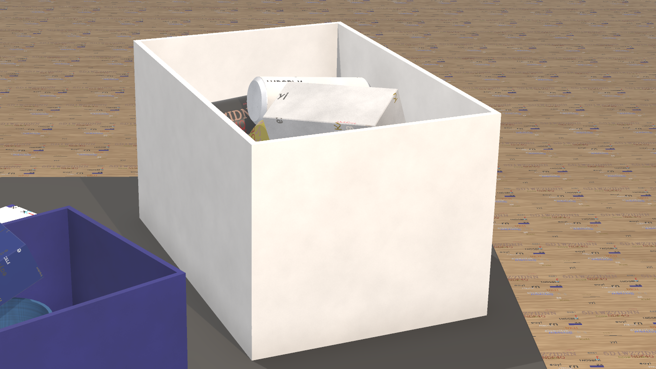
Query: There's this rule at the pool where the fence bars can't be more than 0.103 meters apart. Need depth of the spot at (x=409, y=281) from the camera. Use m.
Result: 1.319 meters.
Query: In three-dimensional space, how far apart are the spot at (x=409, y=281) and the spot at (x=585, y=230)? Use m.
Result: It comes to 1.926 meters.
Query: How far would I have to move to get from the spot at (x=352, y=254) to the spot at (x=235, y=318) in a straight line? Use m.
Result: 0.134 meters
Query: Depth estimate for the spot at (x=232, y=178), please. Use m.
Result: The depth is 1.258 meters.
